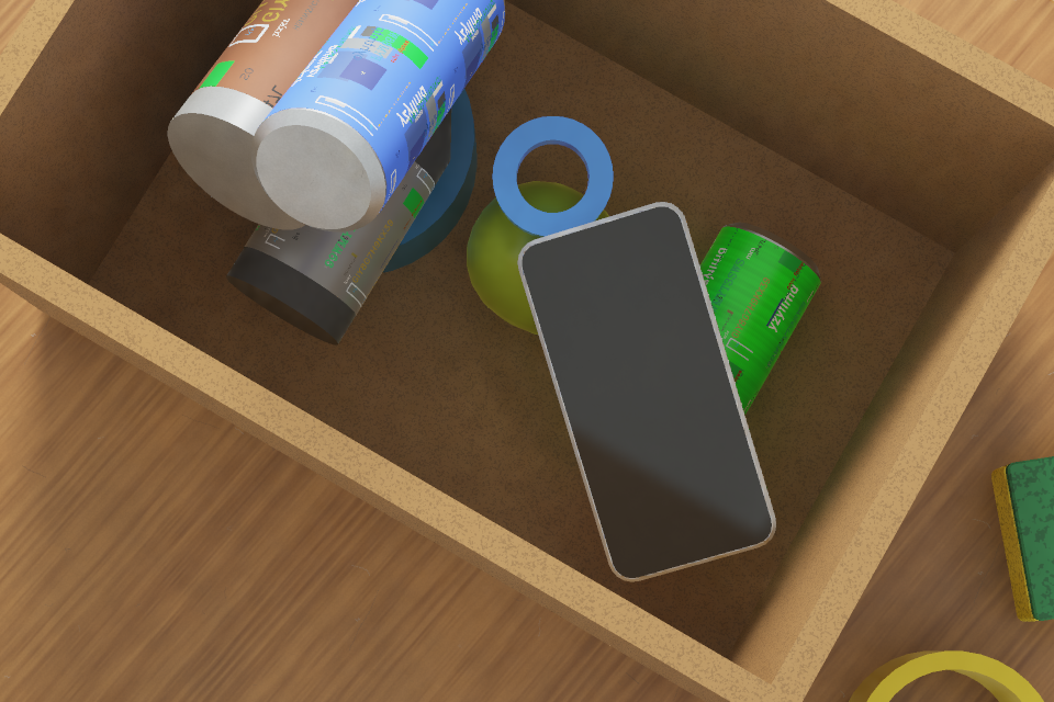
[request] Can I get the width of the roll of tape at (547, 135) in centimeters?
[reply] around 5.2 cm
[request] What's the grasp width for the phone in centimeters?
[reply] around 7.5 cm
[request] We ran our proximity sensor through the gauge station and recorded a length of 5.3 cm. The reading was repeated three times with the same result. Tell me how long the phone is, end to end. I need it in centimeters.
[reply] around 15.6 cm
